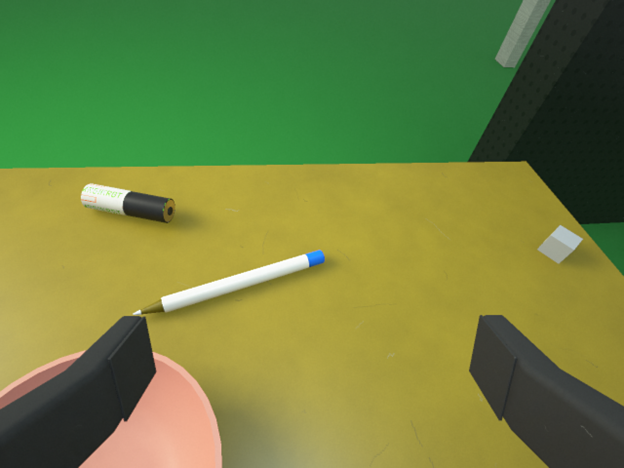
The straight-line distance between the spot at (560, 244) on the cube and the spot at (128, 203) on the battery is 36 cm.
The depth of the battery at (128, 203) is 27 cm.
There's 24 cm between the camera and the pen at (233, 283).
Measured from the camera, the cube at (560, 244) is 28 cm away.
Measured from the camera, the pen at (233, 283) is 24 cm away.
